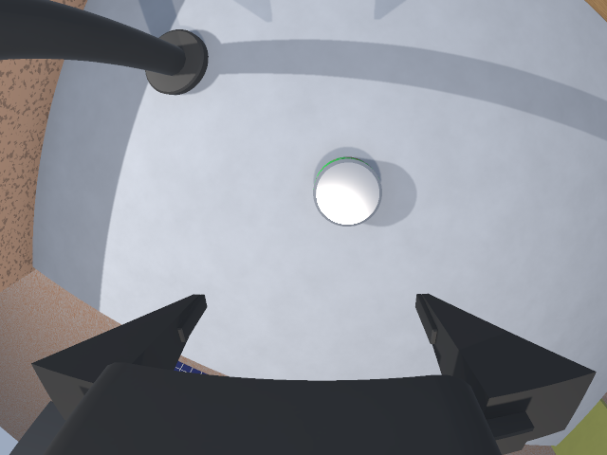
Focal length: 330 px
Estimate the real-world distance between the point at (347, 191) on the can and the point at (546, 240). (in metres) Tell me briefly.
Straight line: 0.337m.
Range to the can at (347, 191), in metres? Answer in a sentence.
The depth is 0.394m.
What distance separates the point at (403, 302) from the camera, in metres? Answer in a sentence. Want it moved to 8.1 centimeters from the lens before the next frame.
The depth is 0.471m.
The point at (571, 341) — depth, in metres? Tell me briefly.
0.476m, roughly.
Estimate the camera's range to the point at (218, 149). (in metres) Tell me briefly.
About 0.426m.
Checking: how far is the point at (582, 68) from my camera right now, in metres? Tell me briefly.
0.334m.
